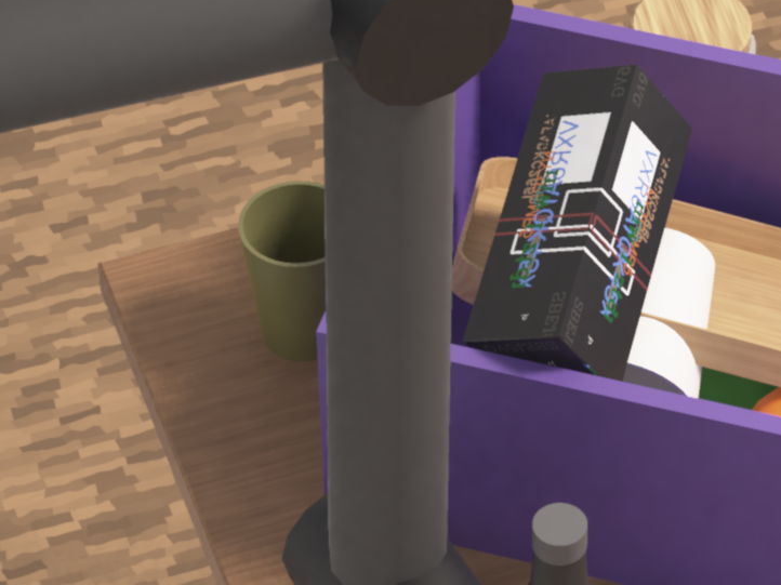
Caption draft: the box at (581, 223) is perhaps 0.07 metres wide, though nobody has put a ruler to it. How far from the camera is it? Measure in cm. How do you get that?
Physical size ≈ 9.7 cm
Edges: (508, 193), (662, 236)
Apparent size = √((662 - 508)² + (236 - 193)²) = 160 px
Focal length ≈ 4090 px
Depth = focal length · physical size / apparent size = 4090 · 9.7 / 160 = 248.0 cm
